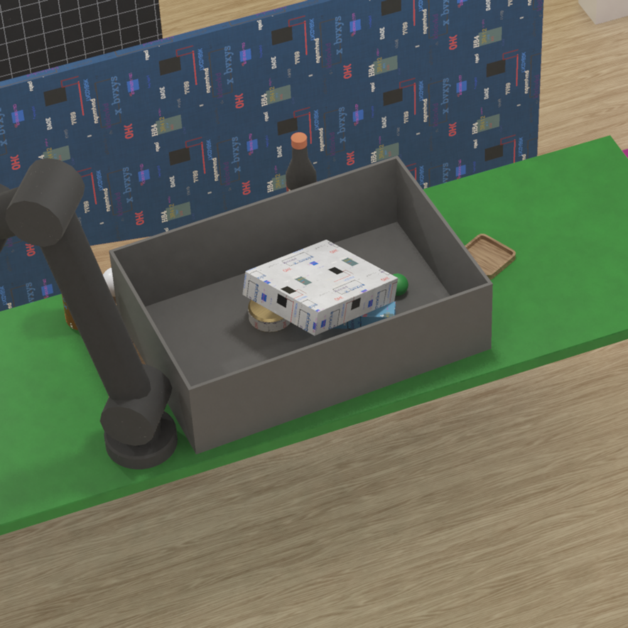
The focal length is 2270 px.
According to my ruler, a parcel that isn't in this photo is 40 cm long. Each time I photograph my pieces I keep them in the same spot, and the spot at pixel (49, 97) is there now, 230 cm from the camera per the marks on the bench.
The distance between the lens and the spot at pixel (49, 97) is 230 cm.
